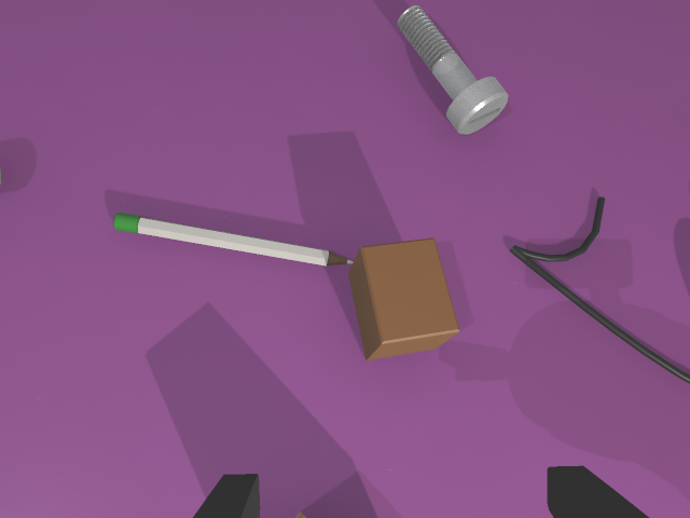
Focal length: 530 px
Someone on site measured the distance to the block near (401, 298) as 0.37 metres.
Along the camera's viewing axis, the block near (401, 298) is 0.37 metres out.
